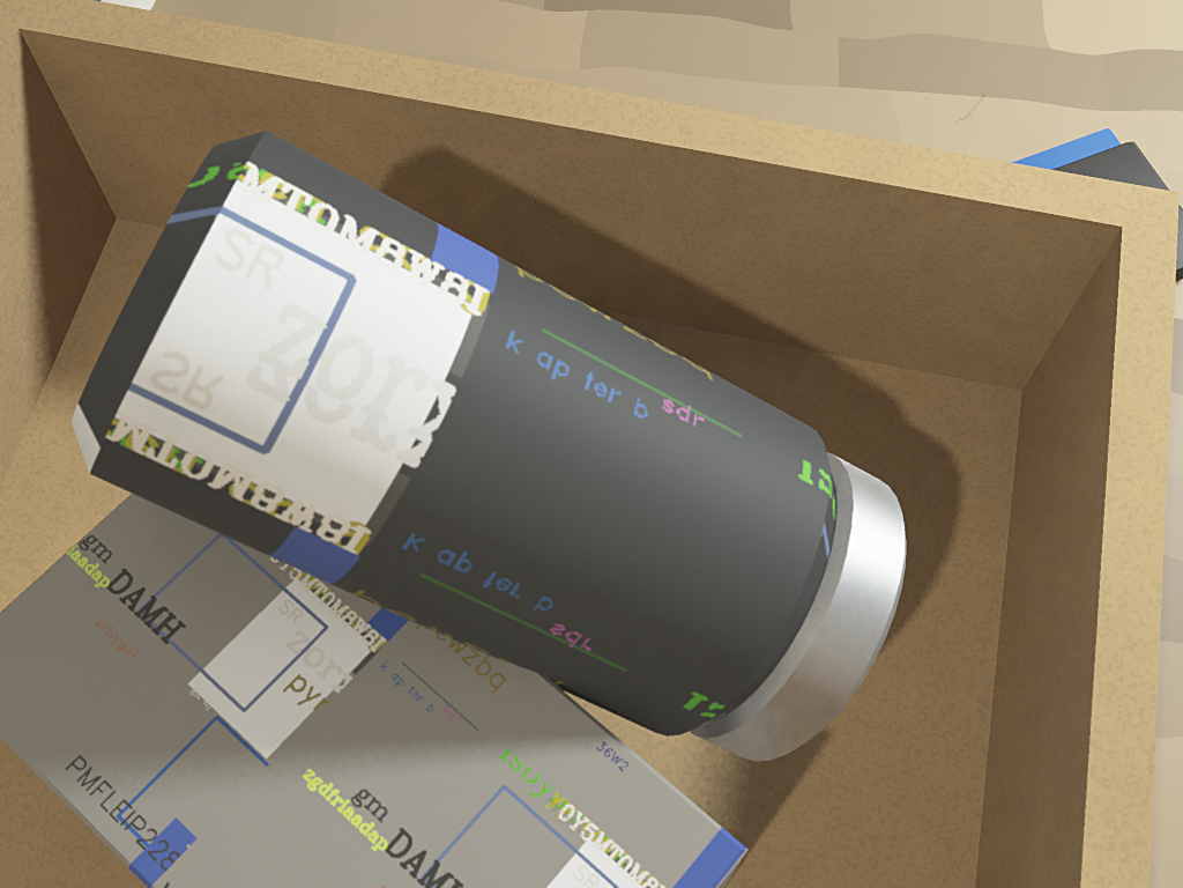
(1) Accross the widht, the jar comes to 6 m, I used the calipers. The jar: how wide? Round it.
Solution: It looks closer to 6 cm, so I'd double-check that 6 m.
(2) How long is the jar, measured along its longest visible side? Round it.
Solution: 13 cm
